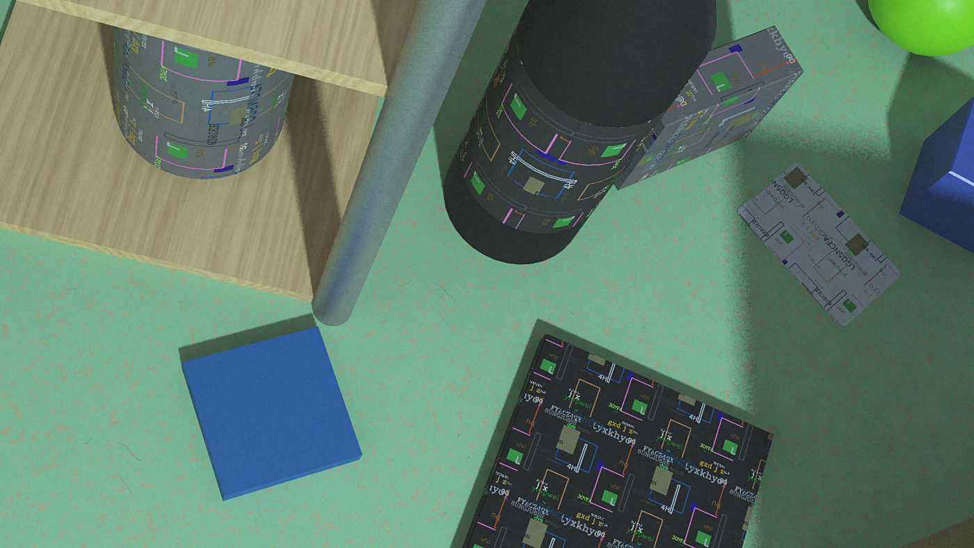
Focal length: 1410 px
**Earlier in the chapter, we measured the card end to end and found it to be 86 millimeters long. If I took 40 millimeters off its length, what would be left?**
46 millimeters.

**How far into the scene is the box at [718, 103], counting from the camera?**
About 710 millimeters.

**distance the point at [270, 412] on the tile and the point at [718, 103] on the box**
About 270 millimeters.

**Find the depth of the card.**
About 781 millimeters.

